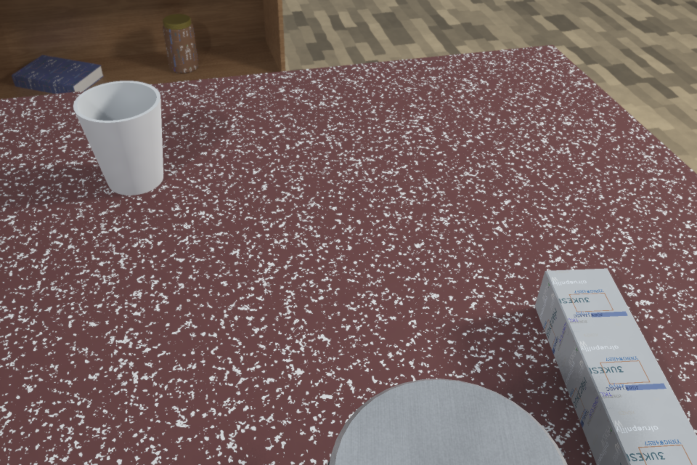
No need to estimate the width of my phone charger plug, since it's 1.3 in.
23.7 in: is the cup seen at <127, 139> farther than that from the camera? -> Nope.
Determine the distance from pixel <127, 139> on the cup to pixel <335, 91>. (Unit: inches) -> ~10.2 in.
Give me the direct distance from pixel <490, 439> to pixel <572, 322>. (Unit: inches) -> ~8.6 in.
